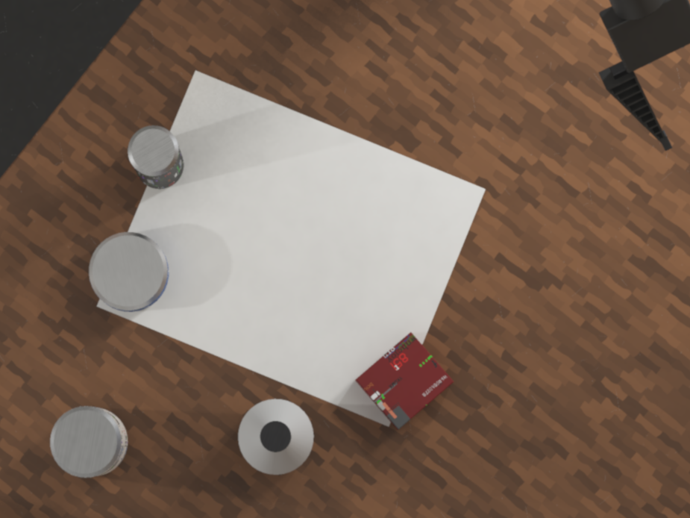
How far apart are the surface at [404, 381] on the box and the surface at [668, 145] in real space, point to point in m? 0.43
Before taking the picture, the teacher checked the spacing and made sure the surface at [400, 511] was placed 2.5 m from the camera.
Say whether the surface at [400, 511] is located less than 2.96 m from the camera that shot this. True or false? true
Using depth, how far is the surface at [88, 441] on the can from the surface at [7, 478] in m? 0.15
